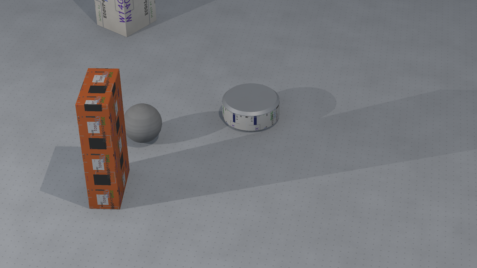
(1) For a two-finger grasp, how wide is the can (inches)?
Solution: 3.3
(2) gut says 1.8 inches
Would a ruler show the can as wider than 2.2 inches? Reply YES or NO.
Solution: YES
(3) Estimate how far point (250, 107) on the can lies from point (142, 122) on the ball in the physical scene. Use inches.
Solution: 6.3
